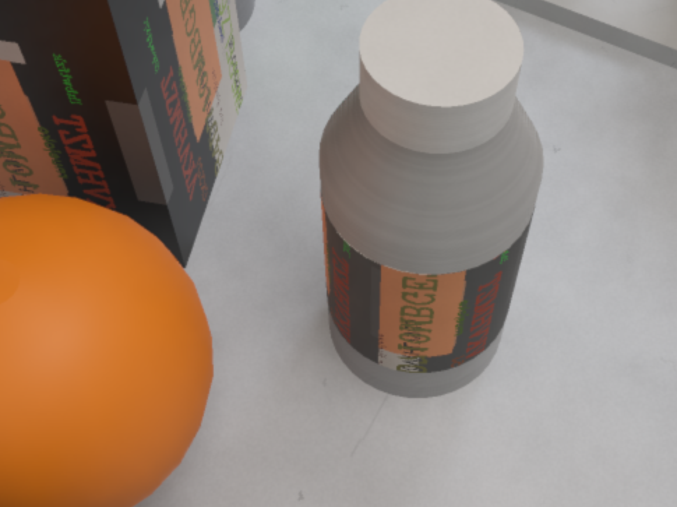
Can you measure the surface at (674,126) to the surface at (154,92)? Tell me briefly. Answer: Roughly 16.3 cm in a straight line.
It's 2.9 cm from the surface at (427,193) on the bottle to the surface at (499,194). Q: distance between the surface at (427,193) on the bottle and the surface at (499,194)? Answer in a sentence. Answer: You said it's 2.9 cm.
